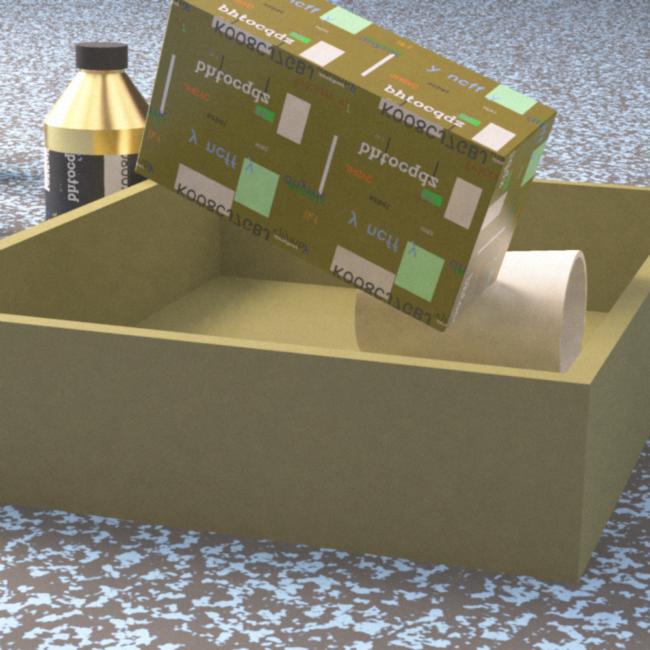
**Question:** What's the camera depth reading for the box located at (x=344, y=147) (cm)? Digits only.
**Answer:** 78

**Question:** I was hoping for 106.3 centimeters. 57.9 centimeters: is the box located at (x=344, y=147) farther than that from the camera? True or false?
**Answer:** True.

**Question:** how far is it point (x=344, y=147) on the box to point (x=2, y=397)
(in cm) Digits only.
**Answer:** 18.7

